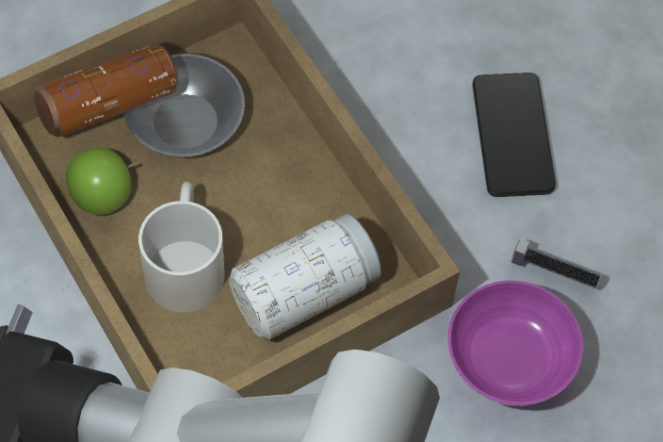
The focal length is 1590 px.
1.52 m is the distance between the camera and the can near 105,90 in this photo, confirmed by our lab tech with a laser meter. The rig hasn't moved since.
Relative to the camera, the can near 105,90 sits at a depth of 1.52 m.
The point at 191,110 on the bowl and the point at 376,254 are 0.27 m apart.
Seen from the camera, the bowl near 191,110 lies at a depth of 1.61 m.
